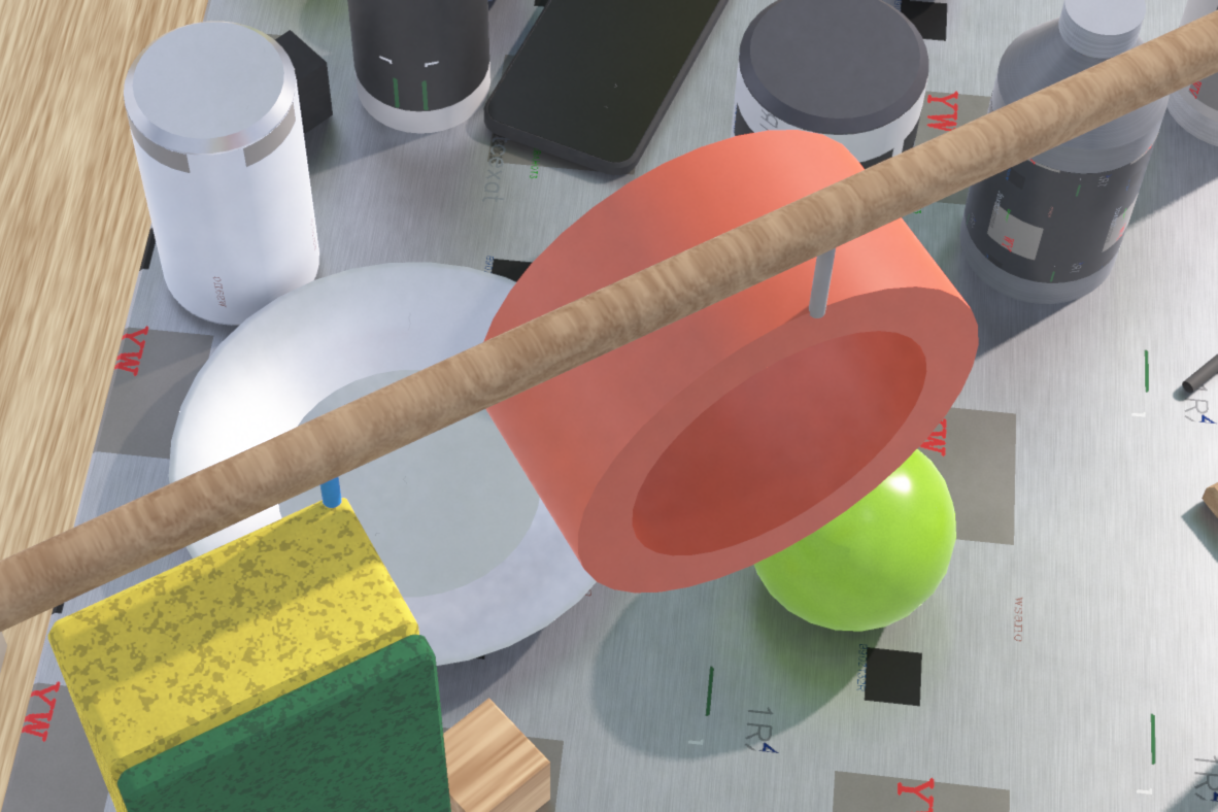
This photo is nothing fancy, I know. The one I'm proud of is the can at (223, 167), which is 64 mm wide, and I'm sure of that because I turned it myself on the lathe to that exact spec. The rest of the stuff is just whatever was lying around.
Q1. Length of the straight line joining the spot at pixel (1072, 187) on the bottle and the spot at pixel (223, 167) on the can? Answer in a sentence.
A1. In the real scene, the spot at pixel (1072, 187) on the bottle and the spot at pixel (223, 167) on the can are separated by 327 mm, point to point.

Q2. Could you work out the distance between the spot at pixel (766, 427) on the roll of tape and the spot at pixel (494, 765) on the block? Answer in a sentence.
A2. The straight-line distance between the spot at pixel (766, 427) on the roll of tape and the spot at pixel (494, 765) on the block is 313 mm.

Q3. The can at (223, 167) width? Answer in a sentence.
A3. For the can at (223, 167), the width is 64 mm.

